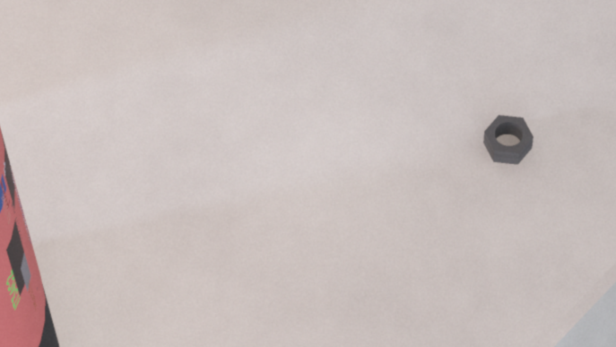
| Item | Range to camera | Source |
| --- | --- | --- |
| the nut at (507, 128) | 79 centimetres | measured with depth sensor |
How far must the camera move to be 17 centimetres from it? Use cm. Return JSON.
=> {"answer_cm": 62}
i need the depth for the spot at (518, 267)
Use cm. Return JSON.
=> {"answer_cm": 76}
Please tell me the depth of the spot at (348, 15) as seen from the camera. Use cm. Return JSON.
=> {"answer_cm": 82}
